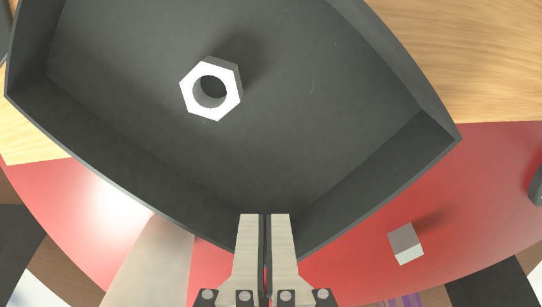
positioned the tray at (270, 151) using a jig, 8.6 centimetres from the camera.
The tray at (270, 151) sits 8.6 centimetres from the camera.
